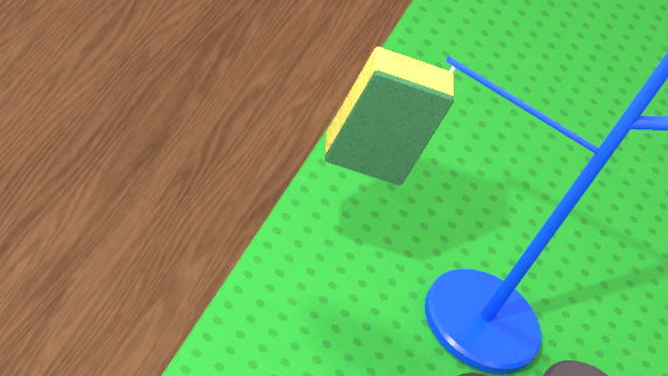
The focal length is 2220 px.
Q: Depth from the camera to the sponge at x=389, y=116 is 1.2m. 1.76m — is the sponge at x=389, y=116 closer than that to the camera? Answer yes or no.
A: yes
